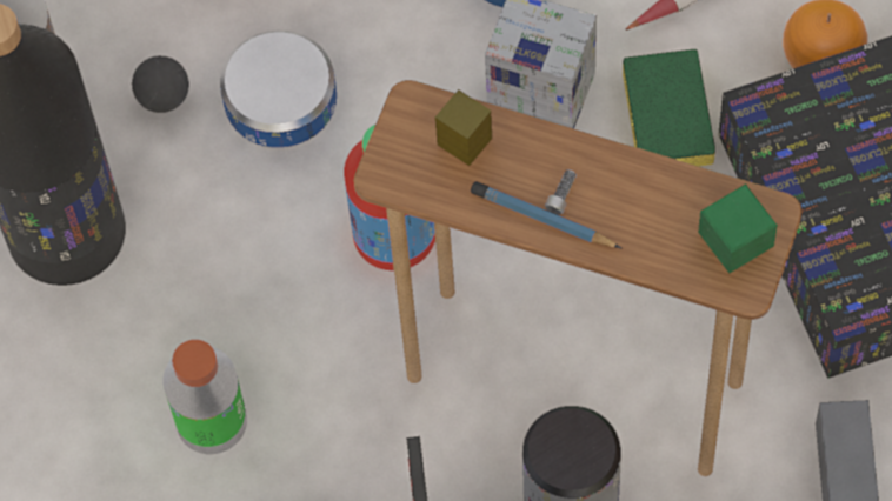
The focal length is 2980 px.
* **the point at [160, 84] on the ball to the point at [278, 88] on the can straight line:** 0.09 m.
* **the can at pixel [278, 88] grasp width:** 0.08 m.
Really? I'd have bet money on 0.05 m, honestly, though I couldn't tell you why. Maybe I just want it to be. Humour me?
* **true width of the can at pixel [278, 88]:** 0.08 m.
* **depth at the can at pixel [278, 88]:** 2.2 m.
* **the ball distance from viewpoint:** 2.19 m.
